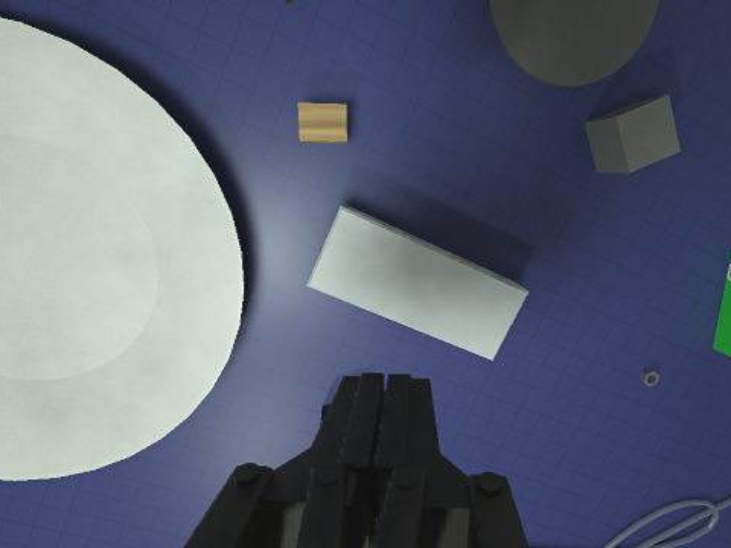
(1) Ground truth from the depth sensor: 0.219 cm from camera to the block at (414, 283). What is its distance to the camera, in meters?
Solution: It looks closer to 0.219 m, so I'd double-check that 0.219 cm.
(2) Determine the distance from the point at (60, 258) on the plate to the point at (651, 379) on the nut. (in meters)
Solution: about 0.349 m
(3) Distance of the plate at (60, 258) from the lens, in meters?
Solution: about 0.23 m
